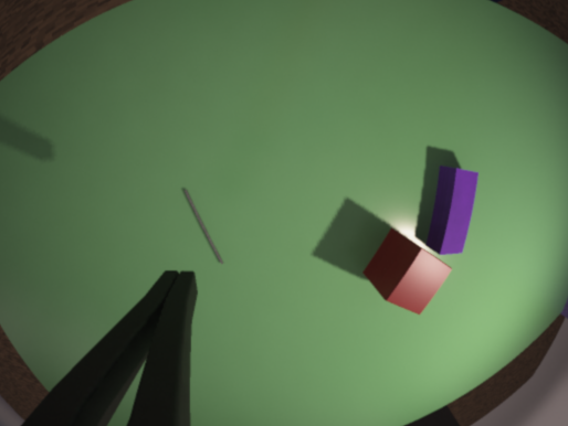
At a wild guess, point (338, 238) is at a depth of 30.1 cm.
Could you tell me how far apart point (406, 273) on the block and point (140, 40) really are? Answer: approximately 29.5 cm
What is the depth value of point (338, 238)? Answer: approximately 22.3 cm
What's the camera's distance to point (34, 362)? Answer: approximately 23.3 cm
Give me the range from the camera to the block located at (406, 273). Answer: approximately 18.2 cm
